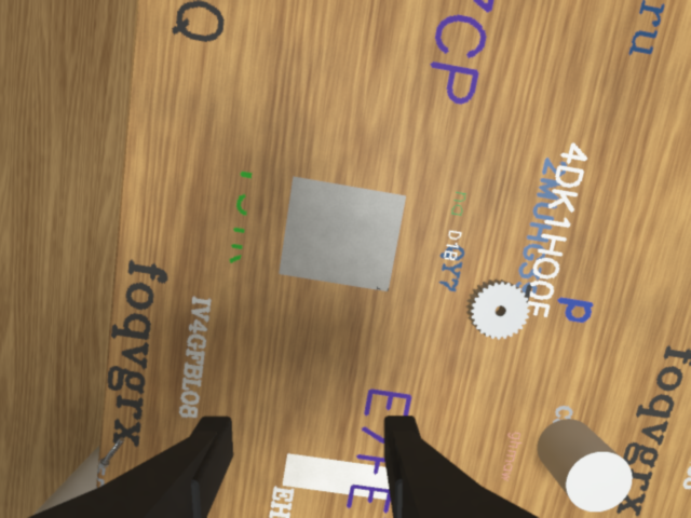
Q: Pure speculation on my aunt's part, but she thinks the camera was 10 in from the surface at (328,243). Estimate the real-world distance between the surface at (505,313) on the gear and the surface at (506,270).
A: 0.9 in
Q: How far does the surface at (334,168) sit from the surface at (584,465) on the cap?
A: 7.3 in
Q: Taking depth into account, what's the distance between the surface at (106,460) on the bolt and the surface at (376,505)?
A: 5.8 in
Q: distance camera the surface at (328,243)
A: 7.9 in
